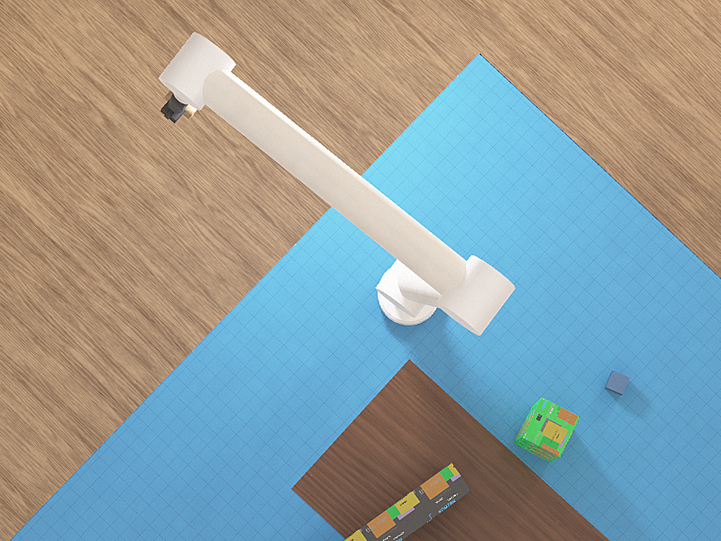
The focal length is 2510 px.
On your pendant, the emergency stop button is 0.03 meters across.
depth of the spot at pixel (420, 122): 4.23 meters
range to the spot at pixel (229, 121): 3.68 meters
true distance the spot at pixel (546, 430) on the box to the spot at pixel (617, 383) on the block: 0.24 meters
